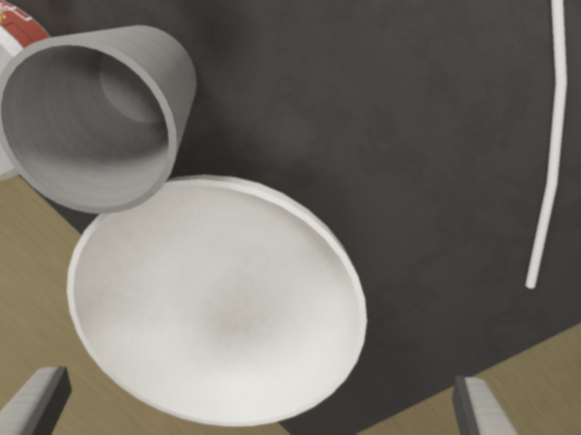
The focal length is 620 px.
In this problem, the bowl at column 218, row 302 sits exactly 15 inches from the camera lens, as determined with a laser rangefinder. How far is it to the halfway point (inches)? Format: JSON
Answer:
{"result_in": 7.5}
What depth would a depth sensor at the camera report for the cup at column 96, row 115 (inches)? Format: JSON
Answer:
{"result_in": 12.4}
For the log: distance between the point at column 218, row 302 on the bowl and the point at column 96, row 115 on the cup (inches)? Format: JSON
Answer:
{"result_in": 5.3}
